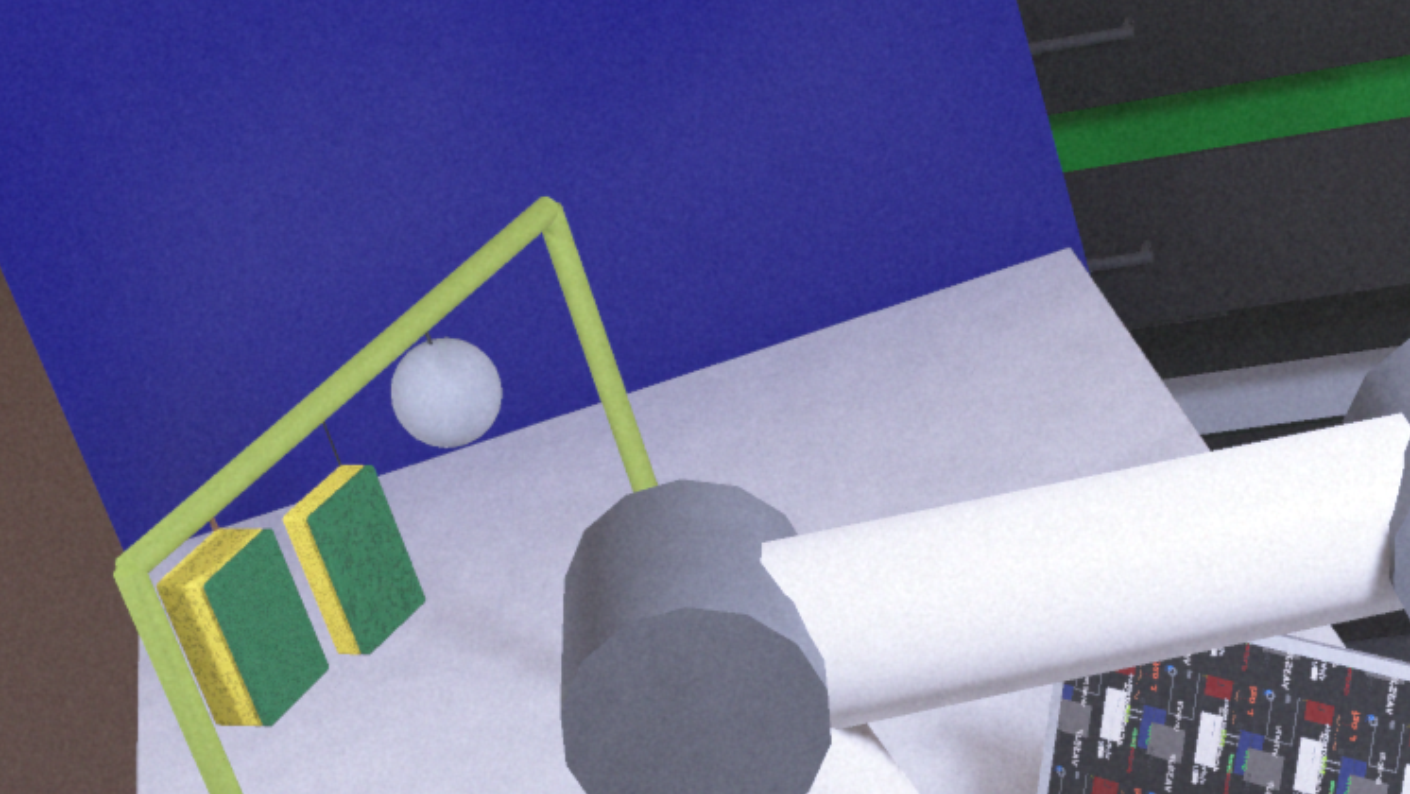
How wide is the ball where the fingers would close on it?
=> My estimate is 0.2 ft.
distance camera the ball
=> It's about 6.9 ft away.
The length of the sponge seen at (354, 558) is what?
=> Roughly 0.3 ft at its longest.
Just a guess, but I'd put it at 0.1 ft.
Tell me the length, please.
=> I make the sponge seen at (354, 558) about 0.3 ft.
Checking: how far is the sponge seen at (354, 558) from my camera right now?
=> Approximately 6.6 ft.
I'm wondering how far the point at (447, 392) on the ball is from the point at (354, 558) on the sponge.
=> It's about 0.4 ft.
